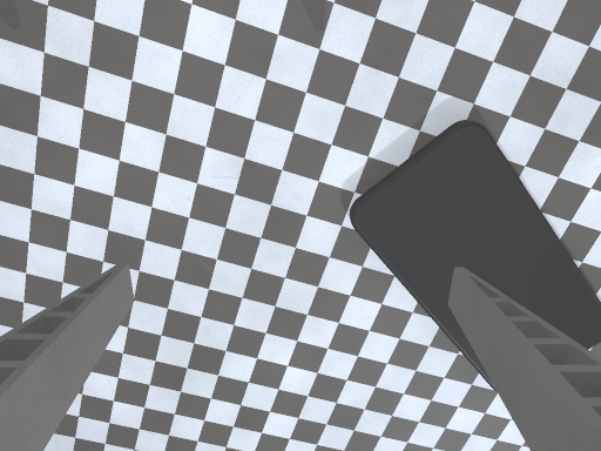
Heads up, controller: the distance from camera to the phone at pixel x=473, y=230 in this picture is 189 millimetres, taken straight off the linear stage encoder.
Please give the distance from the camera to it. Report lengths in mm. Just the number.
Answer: 189
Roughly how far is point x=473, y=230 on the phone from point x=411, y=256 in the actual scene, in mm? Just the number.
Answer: 31
